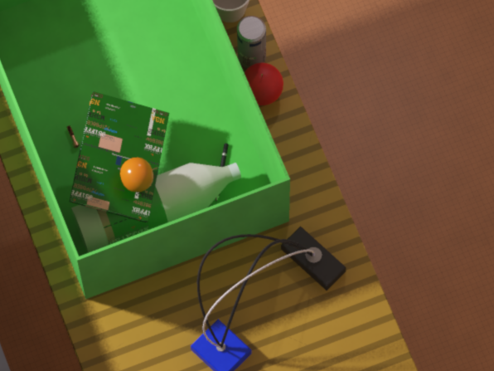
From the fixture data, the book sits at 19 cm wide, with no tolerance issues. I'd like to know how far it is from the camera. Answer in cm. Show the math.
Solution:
Actual span = 19.0 cm (given)
Opposite edges: (80, 149), (158, 165)
Span in pixels = sqrt((158 - 80)^2 + (165 - 149)^2) = 80 px
Focal length: about 2510 px
Distance = focal length * actual span / span in pixels = 2510 * 19.0 / 80 = 596.1 cm
